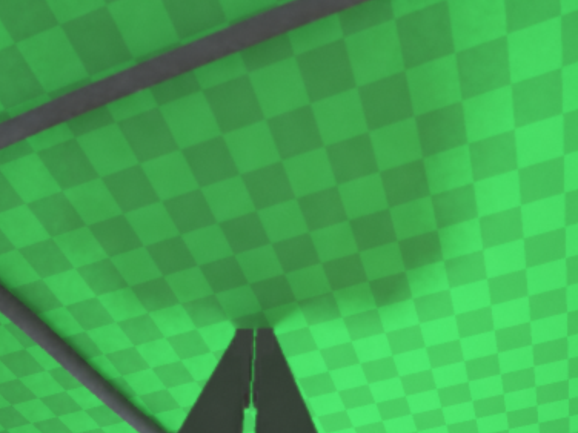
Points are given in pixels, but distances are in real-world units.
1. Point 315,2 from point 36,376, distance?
17.2 centimetres
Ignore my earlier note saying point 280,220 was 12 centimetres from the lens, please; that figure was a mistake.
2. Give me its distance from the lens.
11.7 centimetres
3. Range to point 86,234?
11.8 centimetres
